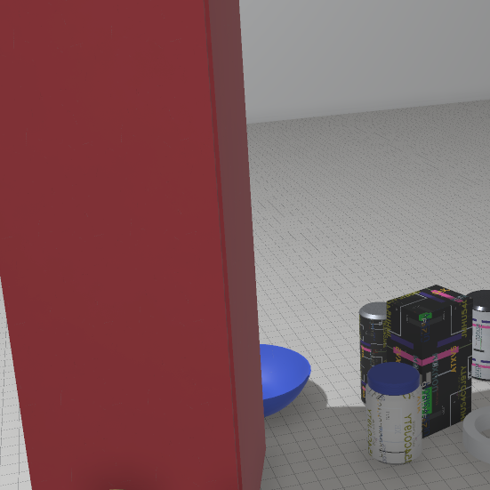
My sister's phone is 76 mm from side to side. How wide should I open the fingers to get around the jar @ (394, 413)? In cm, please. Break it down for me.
Depth ~ 105.4 cm
Edges: (366, 413), (421, 413)
Size in the image = 421 - 366 = 55 px
Focal length ~ 900 px
True size = depth * size in the image / focal length = 105.4 * 55 / 900 = 6.4 cm
